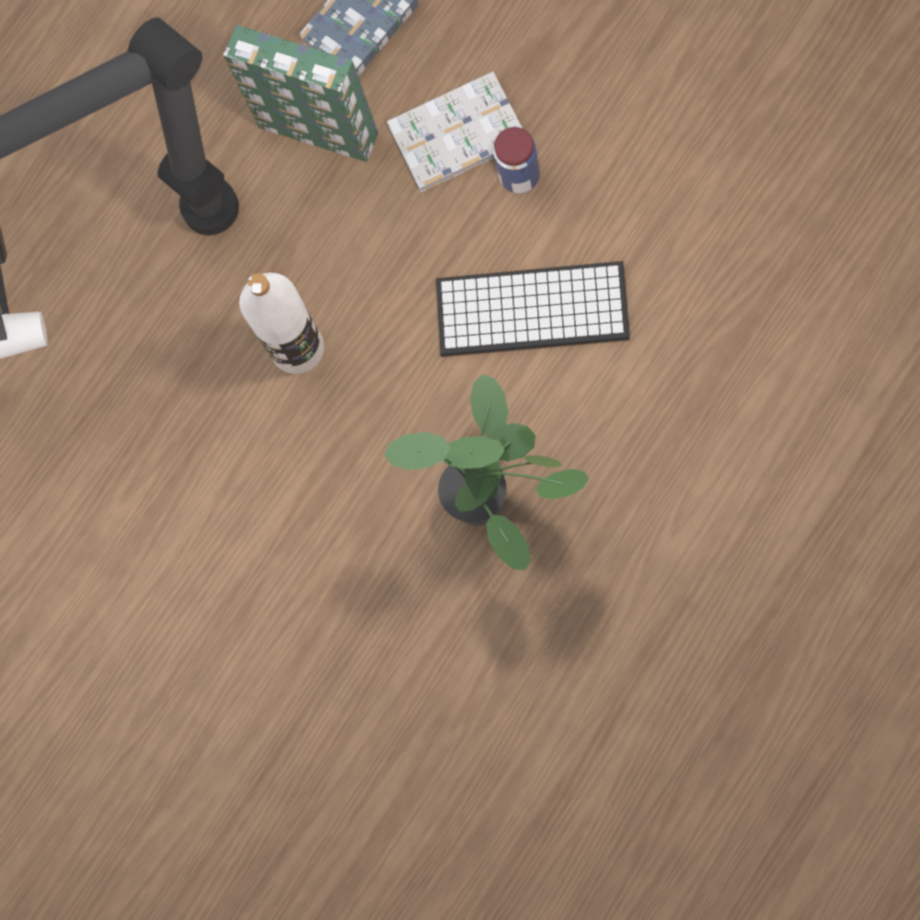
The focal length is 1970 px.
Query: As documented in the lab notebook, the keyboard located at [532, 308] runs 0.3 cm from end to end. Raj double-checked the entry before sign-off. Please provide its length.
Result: That 0.3 cm doesn't fit this picture. I'd estimate 0.3 meters.
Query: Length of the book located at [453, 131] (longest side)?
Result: Approx. 0.19 meters.
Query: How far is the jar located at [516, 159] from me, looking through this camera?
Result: Approx. 3.09 meters.
